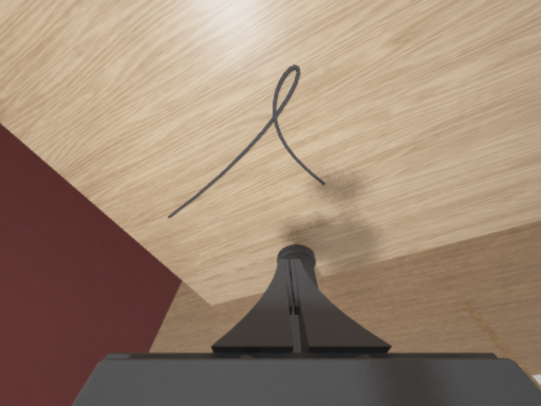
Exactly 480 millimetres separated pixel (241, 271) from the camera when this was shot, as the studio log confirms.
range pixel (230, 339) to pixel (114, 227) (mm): 707
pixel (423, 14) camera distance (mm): 219
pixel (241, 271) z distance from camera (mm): 480
